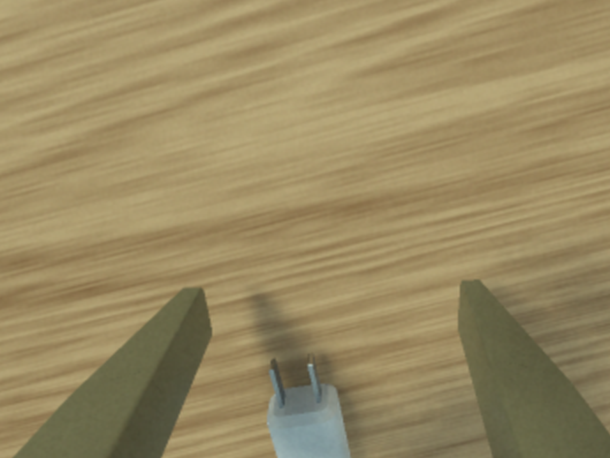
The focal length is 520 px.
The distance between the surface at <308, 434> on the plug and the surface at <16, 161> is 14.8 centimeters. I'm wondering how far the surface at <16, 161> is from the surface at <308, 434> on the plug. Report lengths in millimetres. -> 148 millimeters.
